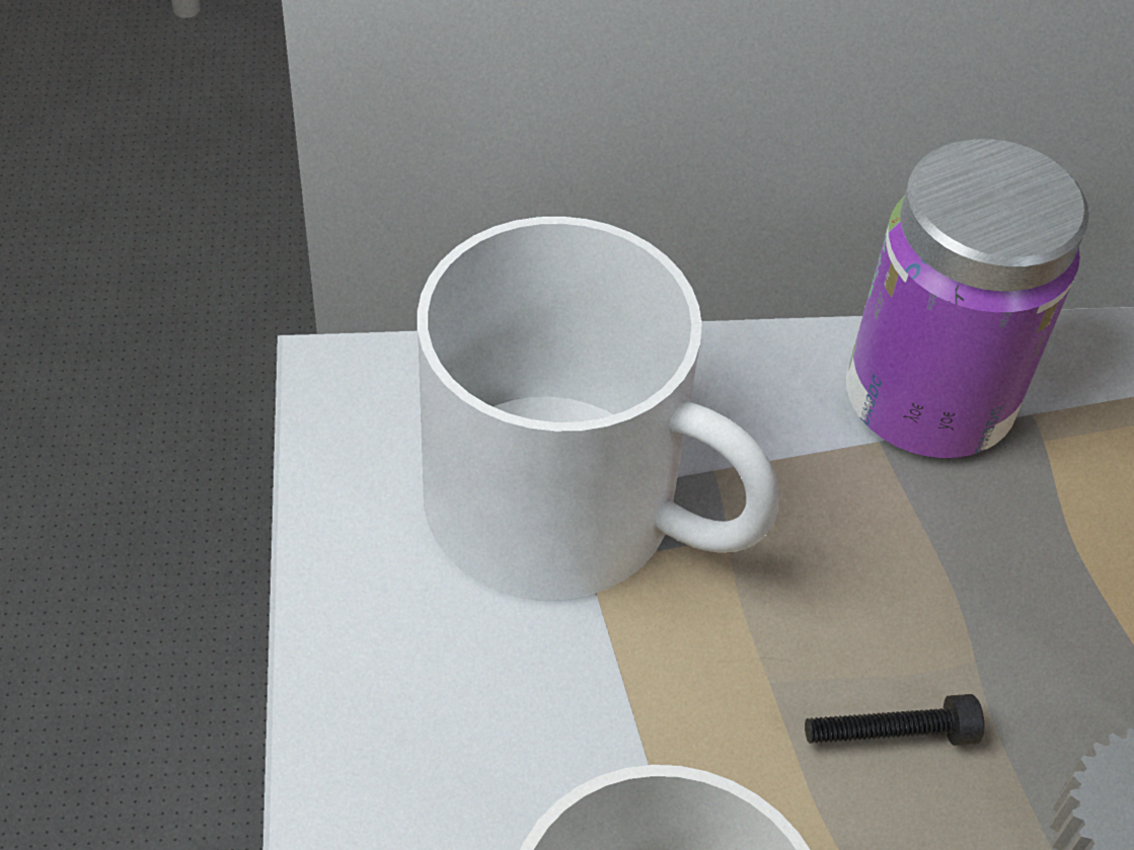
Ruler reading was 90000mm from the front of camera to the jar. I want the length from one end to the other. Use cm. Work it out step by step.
90000mm can't be right, so I'll go by the picture.
Distance ≈ 55.7 cm
Endpoints: (898, 447), (1024, 146)
Apparent span = sqrt((1024 - 898)^2 + (447 - 146)^2) = 326 px
Focal length ≈ 1690 px
Physical span = distance * apparent span / focal length = 55.7 * 326 / 1690 = 10.7 cm
